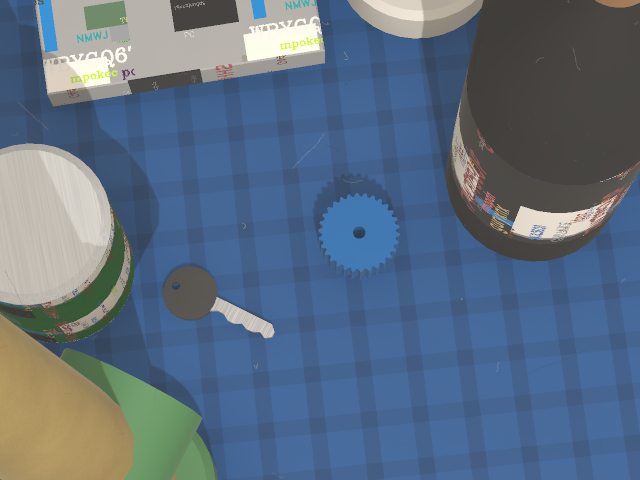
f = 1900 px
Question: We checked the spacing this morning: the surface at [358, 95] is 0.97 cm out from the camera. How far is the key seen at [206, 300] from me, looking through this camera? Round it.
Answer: 0.95 meters

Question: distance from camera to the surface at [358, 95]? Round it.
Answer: That 0.97 cm doesn't fit this picture. I'd estimate 0.97 meters.

